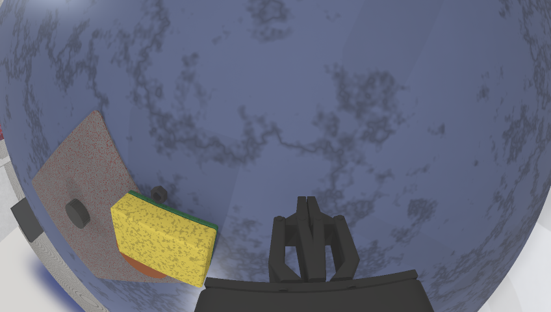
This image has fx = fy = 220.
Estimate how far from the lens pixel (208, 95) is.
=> 16.3cm
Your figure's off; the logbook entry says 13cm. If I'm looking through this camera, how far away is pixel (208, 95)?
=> 13cm
